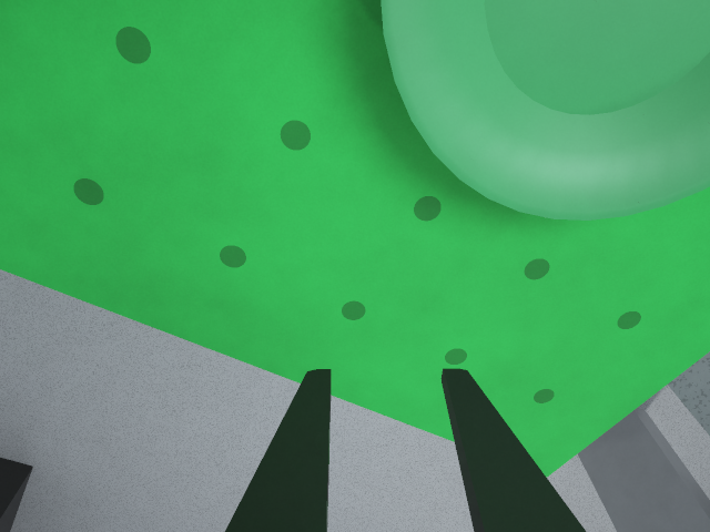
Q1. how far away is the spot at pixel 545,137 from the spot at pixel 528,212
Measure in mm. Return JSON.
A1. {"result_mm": 26}

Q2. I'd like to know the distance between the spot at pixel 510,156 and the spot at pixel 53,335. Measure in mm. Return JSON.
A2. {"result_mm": 1356}

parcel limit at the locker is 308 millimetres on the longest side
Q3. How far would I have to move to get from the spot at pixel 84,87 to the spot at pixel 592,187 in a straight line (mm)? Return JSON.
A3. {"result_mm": 175}

